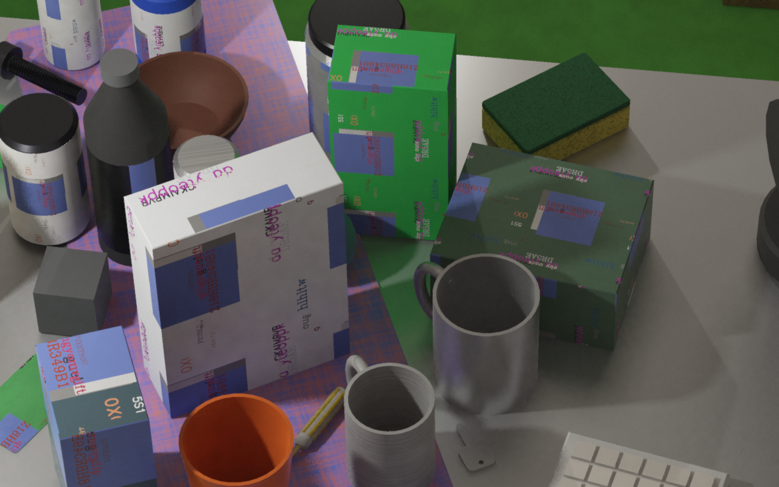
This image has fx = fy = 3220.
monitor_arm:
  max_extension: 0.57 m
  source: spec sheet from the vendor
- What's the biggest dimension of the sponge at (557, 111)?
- 0.11 m
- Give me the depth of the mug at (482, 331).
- 2.59 m
